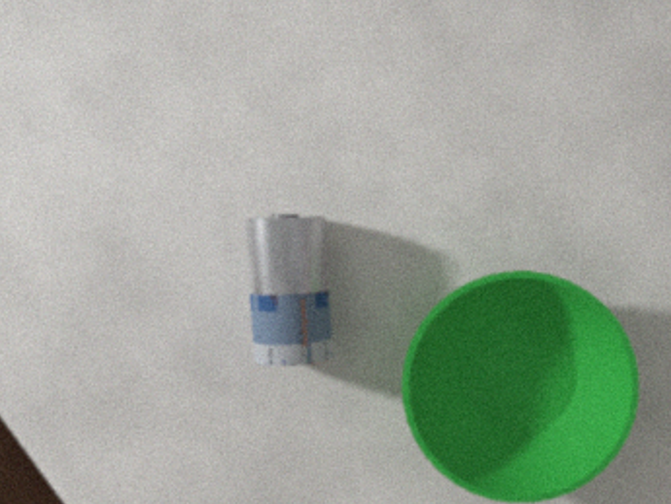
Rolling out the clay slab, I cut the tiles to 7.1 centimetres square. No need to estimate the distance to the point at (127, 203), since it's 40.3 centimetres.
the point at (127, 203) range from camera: 40.3 centimetres.
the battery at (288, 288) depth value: 35.7 centimetres.
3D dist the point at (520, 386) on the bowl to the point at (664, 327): 7 centimetres.
